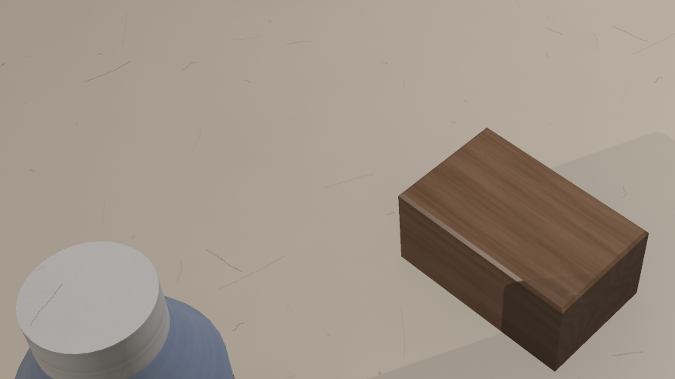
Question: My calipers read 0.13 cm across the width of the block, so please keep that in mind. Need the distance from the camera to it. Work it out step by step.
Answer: 0.13 cm can't be right, so I'll go by the picture.
True size: about 5.2 cm
Opposite edges: (470, 307), (566, 179)
Apparent size = sqrt((566 - 470)^2 + (307 - 179)^2) = 160 px
Focal length: about 1160 px
Distance = focal length * true size / apparent size = 1160 * 5.2 / 160 = 37.7 cm
